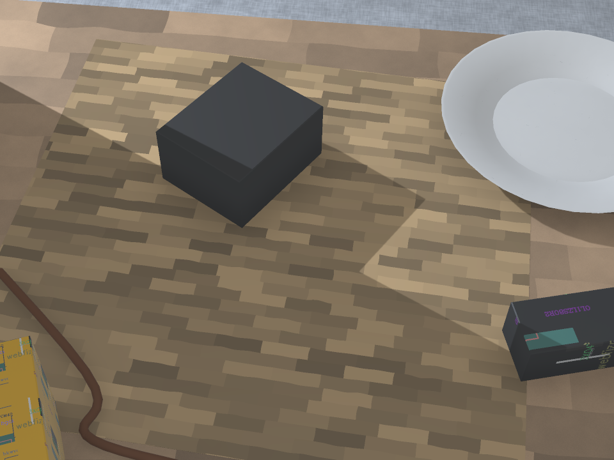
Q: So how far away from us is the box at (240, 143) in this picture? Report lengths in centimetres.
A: Around 78.5 centimetres
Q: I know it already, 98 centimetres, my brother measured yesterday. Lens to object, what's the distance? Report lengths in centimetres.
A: 98 centimetres
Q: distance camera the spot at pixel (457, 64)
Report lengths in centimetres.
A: Around 113 centimetres
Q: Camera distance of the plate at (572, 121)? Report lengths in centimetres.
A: Around 110.4 centimetres
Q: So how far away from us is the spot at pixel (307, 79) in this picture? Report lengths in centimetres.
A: Around 114.9 centimetres
